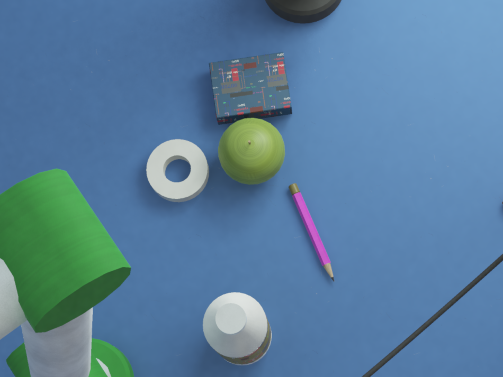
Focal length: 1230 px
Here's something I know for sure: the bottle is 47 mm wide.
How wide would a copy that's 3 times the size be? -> 141 mm
